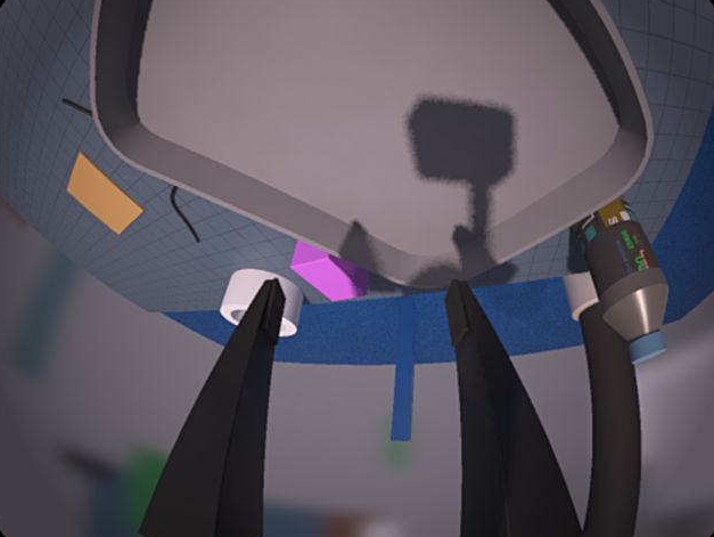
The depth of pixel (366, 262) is 22.3 cm.
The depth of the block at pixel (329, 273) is 24.5 cm.
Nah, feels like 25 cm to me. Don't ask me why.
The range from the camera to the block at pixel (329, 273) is 24.5 cm.
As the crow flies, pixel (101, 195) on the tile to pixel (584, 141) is 45.2 cm.
